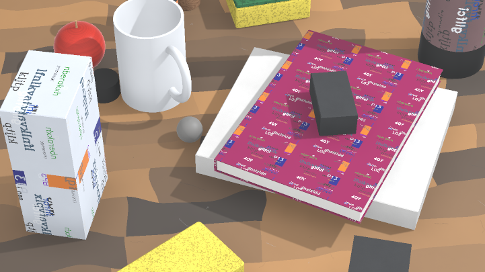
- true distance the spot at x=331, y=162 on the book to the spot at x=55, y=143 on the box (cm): 28
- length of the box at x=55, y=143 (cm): 19
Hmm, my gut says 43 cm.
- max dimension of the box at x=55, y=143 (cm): 19
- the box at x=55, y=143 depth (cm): 95
